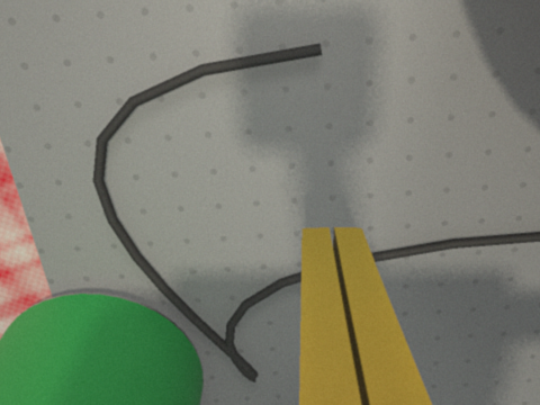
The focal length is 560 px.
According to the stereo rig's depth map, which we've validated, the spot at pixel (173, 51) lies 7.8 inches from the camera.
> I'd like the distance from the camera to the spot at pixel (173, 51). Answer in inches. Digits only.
7.8
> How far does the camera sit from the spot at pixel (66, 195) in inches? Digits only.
8.9
